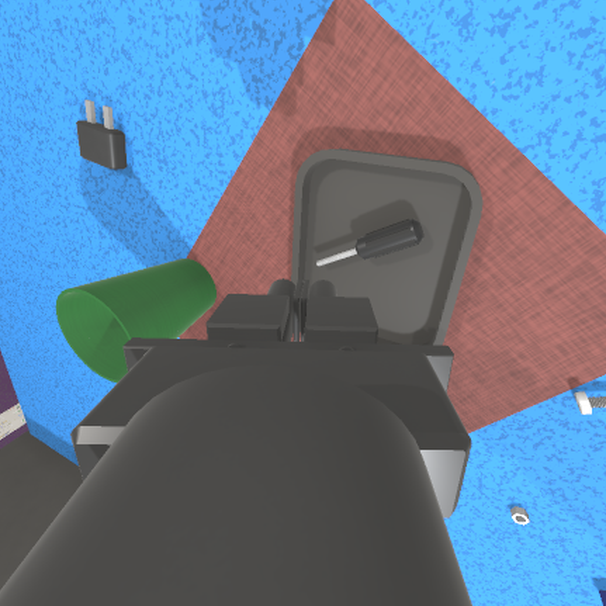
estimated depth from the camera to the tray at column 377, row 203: 225 mm
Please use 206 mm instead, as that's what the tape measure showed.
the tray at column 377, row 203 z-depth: 206 mm
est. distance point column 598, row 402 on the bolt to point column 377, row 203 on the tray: 194 mm
